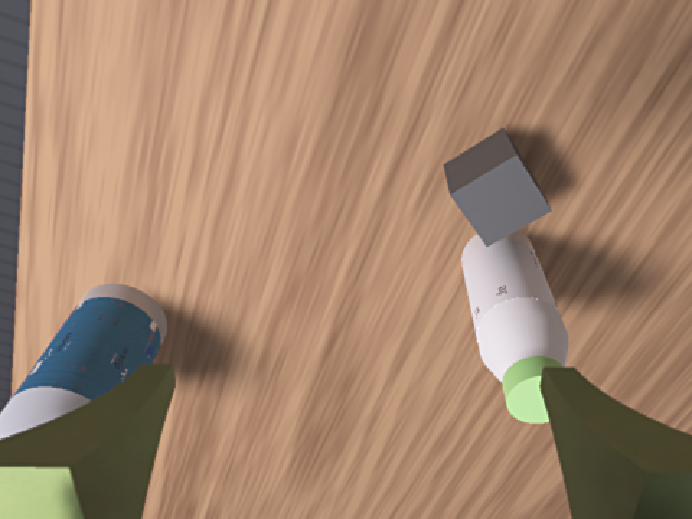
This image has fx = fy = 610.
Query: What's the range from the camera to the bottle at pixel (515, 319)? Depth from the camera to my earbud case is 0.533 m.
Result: Roughly 0.293 m
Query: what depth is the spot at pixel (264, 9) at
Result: Roughly 0.305 m
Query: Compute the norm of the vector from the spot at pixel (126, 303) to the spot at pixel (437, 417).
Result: Roughly 0.237 m
